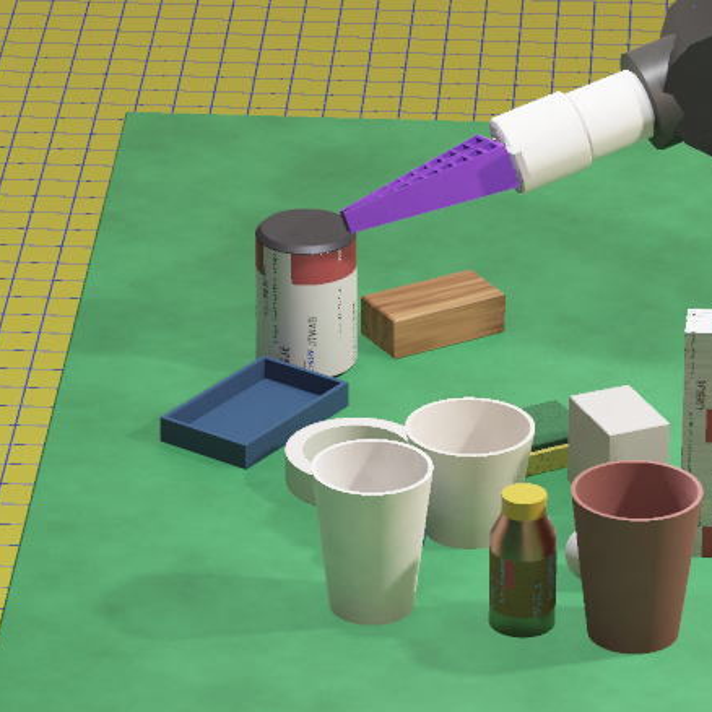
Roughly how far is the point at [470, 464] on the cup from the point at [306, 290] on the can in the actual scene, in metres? ~0.29 m
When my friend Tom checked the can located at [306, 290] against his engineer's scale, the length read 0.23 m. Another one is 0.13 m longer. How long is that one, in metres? 0.36 m
